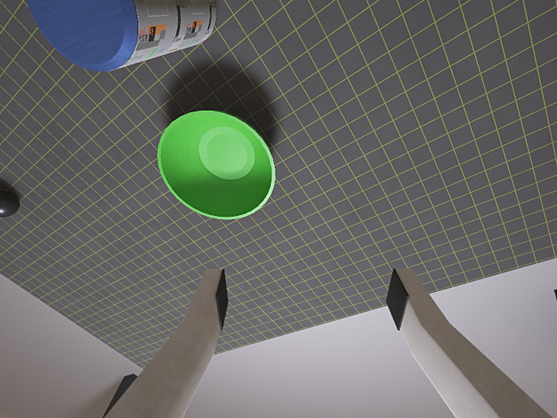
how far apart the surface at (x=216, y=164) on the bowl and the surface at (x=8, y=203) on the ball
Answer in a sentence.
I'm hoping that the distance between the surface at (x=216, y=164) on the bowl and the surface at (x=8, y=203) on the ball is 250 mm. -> It's about 273 mm.
